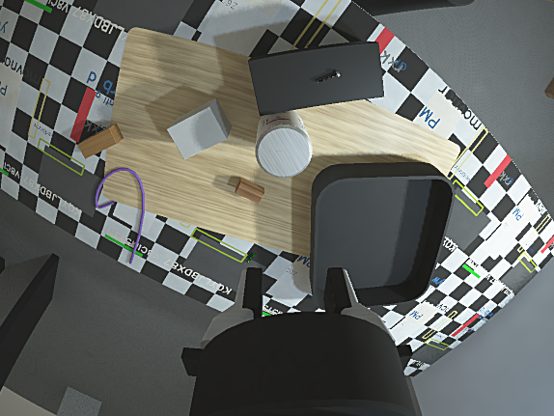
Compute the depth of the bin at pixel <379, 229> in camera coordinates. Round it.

24 inches

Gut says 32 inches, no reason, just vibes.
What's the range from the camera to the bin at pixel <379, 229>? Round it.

24 inches

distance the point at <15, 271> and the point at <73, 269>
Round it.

21 inches

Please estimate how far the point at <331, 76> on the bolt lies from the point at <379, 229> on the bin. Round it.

13 inches

